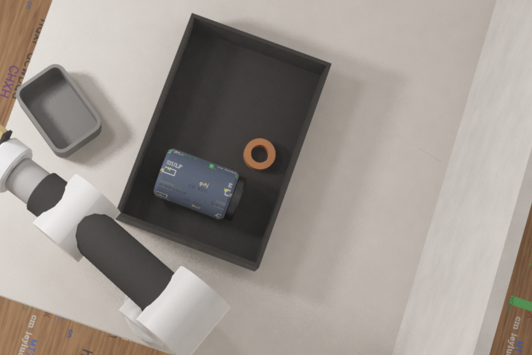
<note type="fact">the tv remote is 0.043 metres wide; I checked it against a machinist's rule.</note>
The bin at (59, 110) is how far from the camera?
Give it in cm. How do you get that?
Actual size ≈ 10.5 cm
Opposite edges: (36, 127), (82, 93)
Apparent size = sqrt((82 - 36)^2 + (127 - 93)^2) = 57 px
Focal length ≈ 1180 px
Depth = focal length * actual size / apparent size = 1180 * 10.5 / 57 = 217.4 cm
